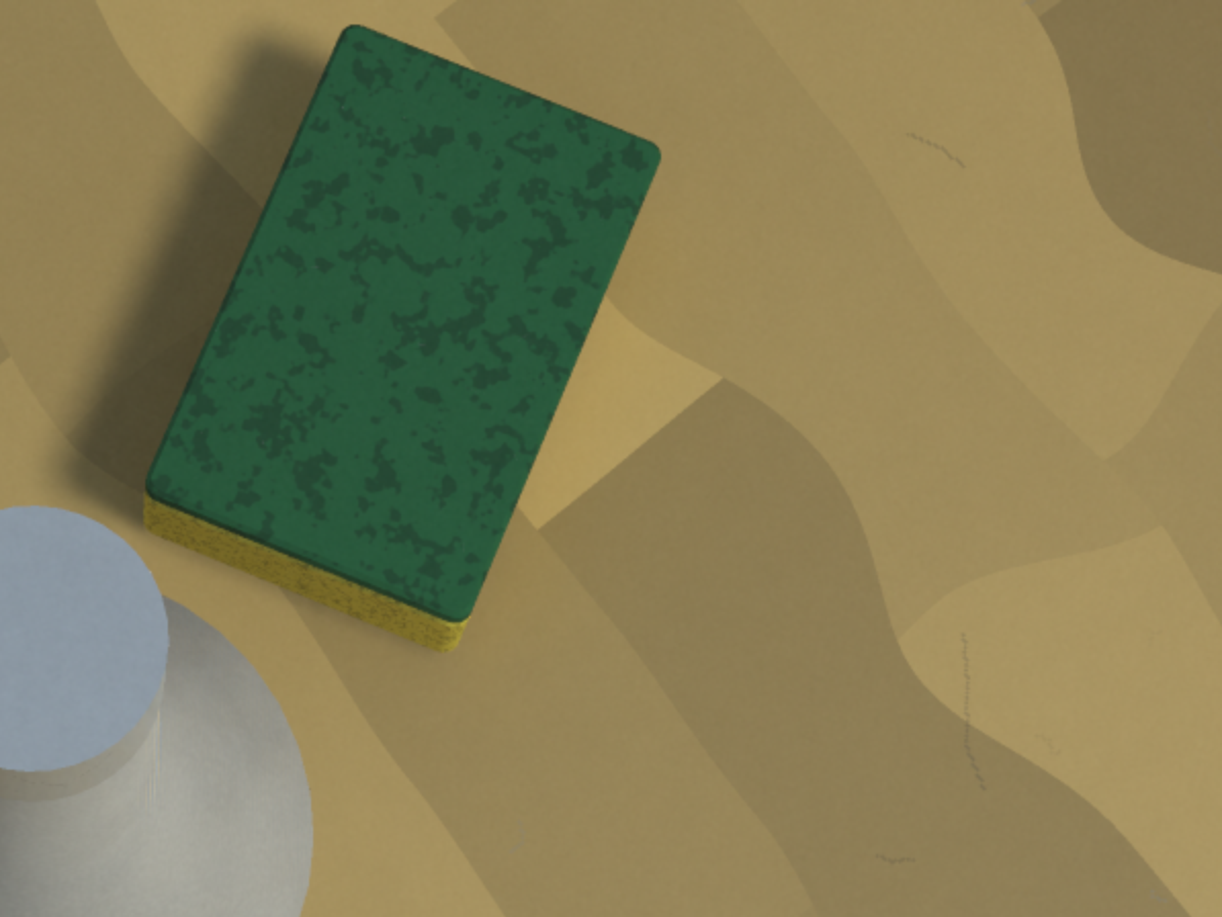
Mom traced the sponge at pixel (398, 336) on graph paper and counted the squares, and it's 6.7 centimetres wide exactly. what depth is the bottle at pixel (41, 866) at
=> 50.4 centimetres
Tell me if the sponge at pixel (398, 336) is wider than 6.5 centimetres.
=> Yes
